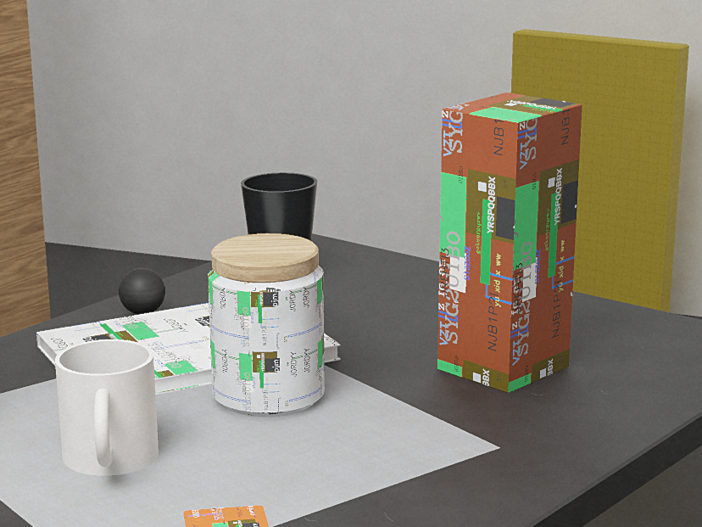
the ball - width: 4.1 centimetres
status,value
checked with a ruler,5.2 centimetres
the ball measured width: 5.2 centimetres
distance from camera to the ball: 172.8 centimetres
